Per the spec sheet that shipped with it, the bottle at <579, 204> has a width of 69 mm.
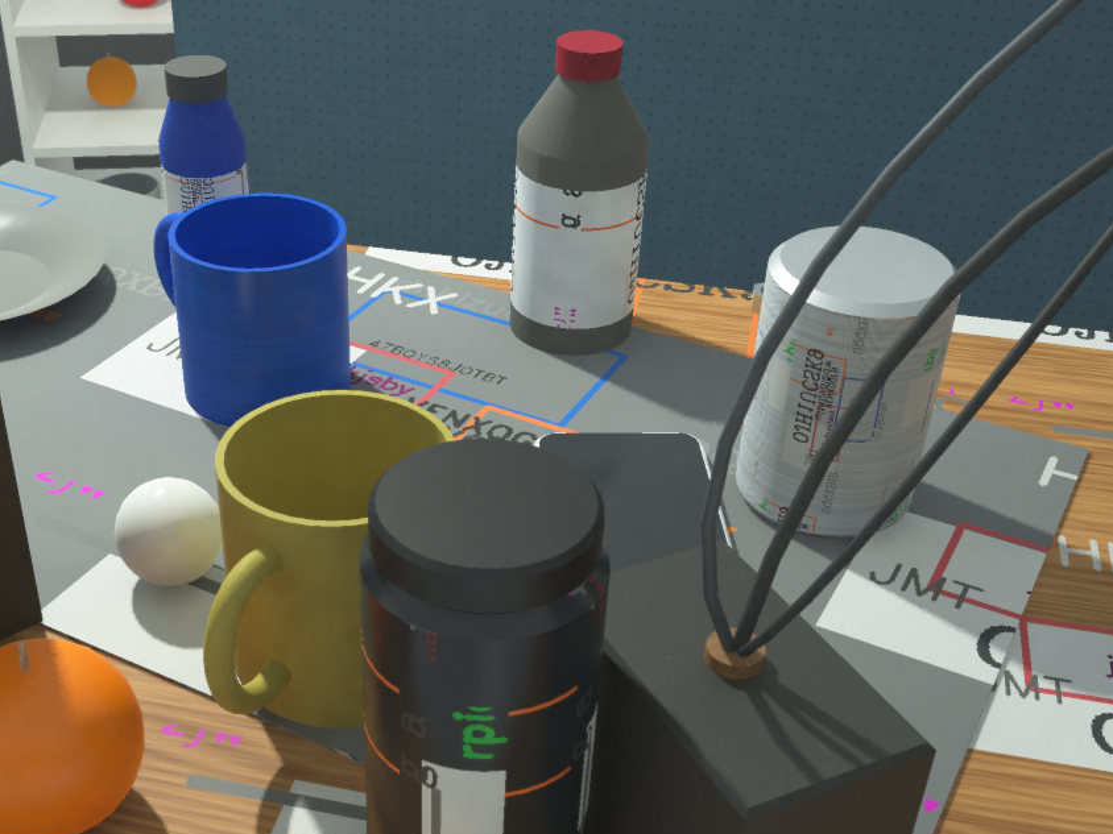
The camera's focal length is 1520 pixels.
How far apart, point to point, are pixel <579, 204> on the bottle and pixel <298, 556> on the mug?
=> Approximately 327 mm.
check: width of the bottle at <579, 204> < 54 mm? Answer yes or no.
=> No.
